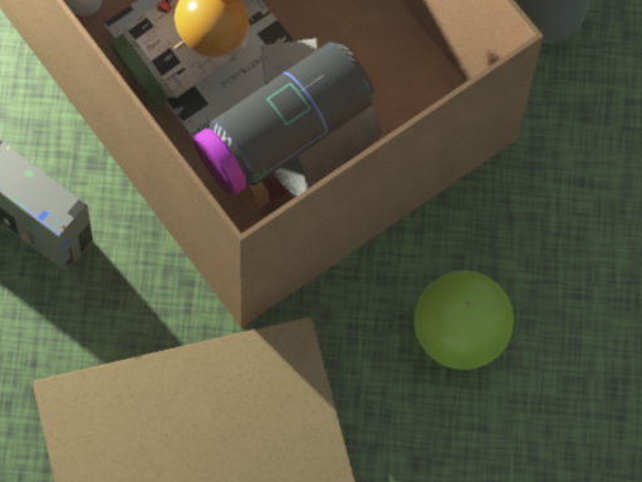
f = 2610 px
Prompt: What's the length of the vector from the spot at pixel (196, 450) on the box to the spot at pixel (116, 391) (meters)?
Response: roughly 0.09 m

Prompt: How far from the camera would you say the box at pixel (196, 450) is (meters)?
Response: The box at pixel (196, 450) sits about 2.17 m away.

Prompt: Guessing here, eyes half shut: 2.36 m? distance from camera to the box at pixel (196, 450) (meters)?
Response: Roughly 2.17 m.

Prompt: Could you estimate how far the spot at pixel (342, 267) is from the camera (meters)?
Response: That's 2.26 m.

